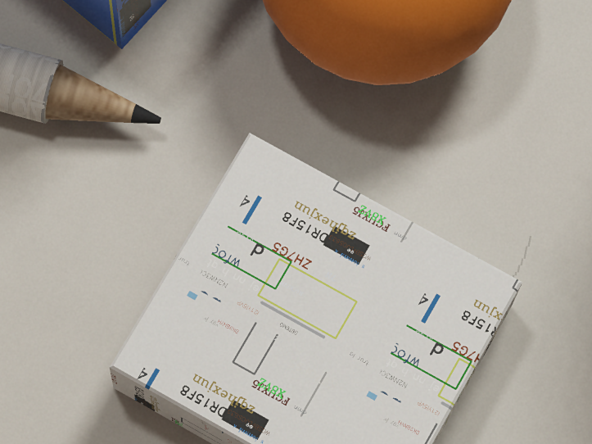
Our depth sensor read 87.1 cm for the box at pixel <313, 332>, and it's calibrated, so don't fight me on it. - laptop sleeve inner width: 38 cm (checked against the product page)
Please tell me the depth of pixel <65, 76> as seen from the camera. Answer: 90.9 cm.
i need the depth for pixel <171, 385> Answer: 86.5 cm.
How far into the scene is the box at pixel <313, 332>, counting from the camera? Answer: 87.1 cm.
